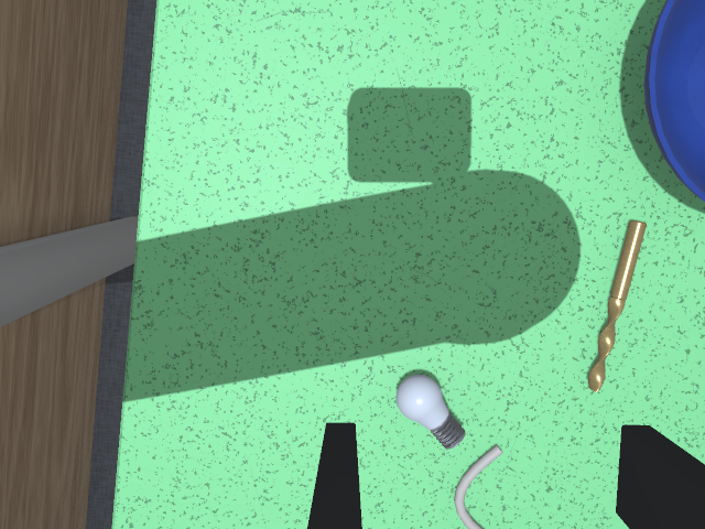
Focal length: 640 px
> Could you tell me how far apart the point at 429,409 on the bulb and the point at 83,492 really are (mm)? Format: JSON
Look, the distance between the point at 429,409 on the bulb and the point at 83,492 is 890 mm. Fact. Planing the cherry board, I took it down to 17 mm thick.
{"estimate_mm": 890}
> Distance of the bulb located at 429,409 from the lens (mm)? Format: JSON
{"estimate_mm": 272}
